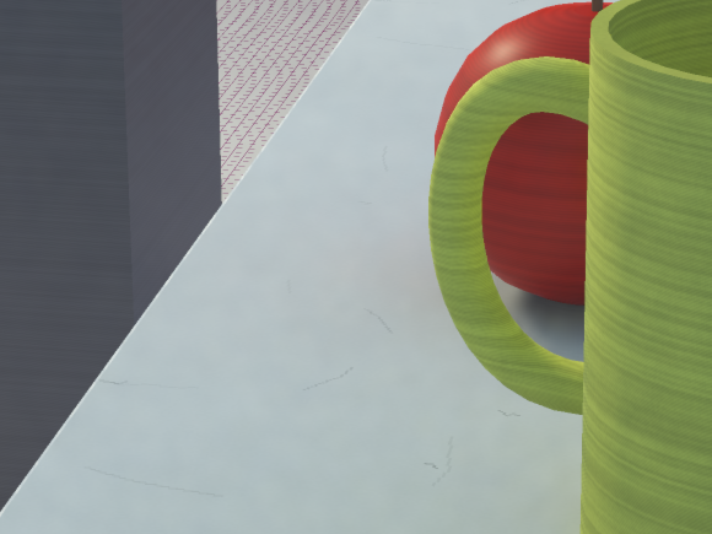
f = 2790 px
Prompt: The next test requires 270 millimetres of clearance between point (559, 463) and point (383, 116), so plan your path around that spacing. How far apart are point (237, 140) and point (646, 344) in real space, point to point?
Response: 2384 millimetres

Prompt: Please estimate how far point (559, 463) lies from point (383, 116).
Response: 231 millimetres

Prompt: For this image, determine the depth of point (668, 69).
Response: 448 millimetres

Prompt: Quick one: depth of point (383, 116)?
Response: 755 millimetres

